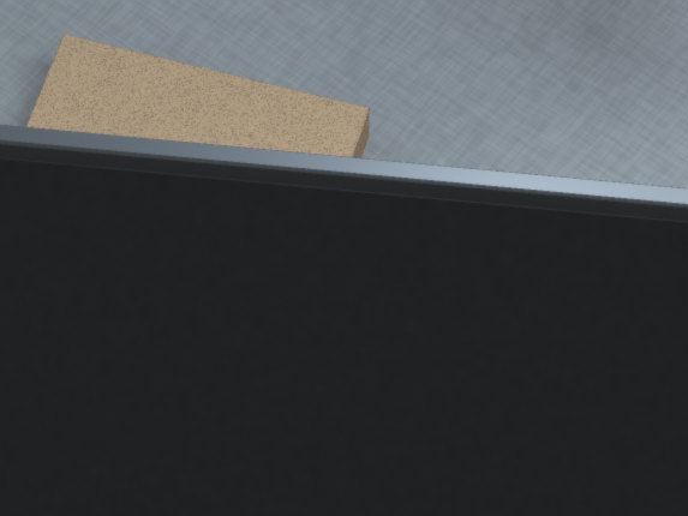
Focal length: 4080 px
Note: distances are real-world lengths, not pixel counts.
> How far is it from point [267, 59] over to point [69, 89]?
approx. 0.1 meters
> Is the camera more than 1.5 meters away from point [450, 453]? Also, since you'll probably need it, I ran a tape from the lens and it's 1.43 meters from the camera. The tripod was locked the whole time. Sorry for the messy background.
no
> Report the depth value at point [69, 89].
approx. 1.83 meters
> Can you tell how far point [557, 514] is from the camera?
approx. 1.46 meters
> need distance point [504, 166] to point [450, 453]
approx. 0.43 meters
